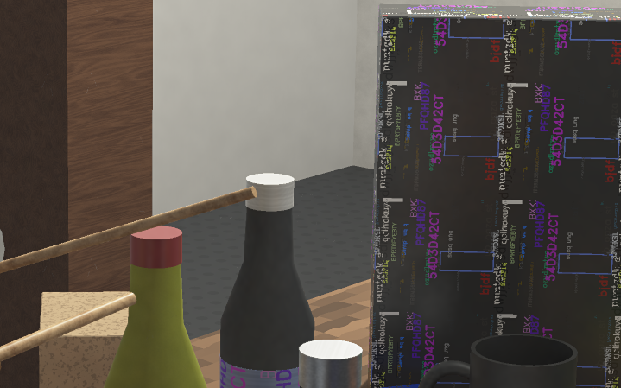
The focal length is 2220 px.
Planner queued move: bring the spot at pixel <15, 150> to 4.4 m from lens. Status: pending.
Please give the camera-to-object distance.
Looks like 3.4 m.

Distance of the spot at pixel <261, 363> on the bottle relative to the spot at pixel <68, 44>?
~1.96 m

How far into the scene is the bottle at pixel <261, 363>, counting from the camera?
1.39 m, roughly.

